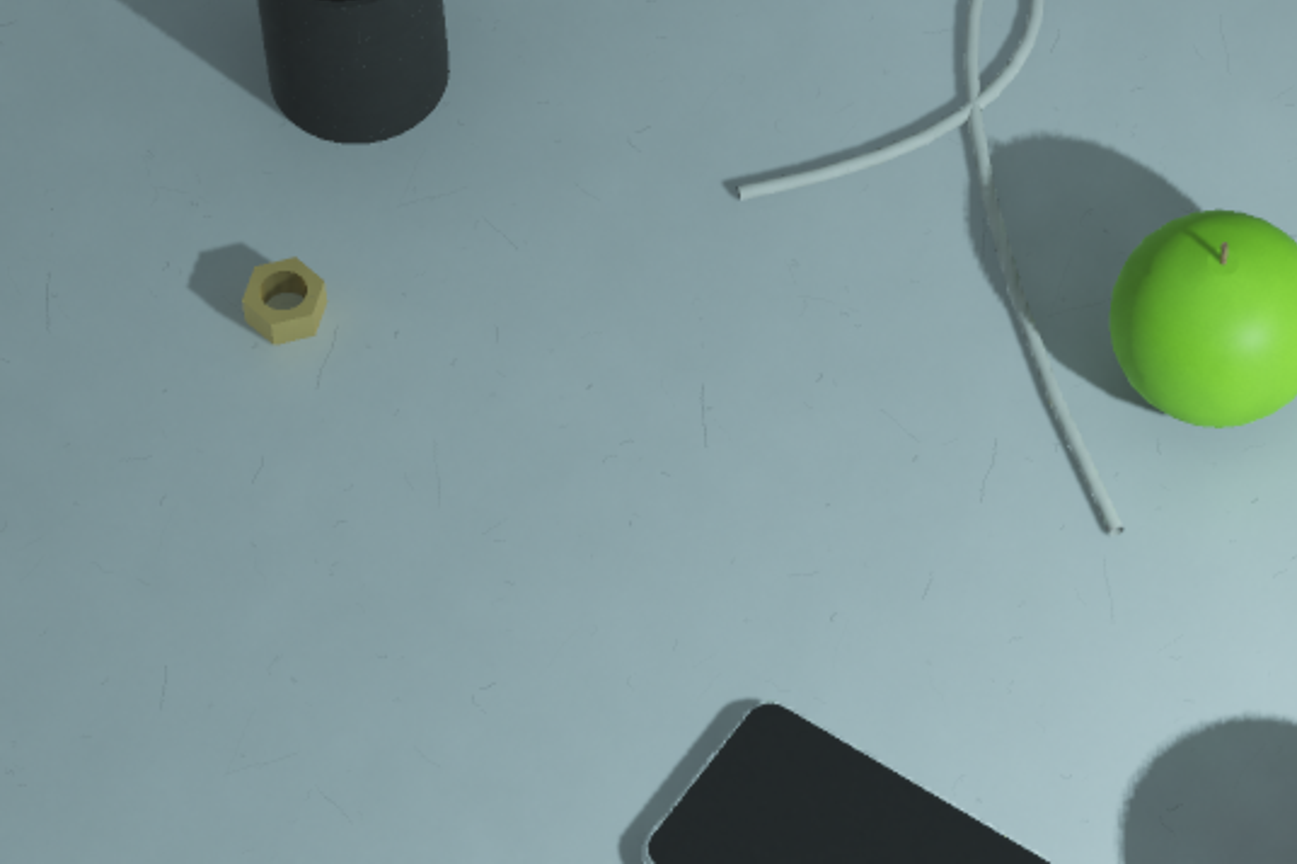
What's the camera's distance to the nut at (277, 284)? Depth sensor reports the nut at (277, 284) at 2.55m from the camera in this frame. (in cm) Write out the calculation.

Depth = 255.0 cm (your figure)
Answer: 255.0 cm
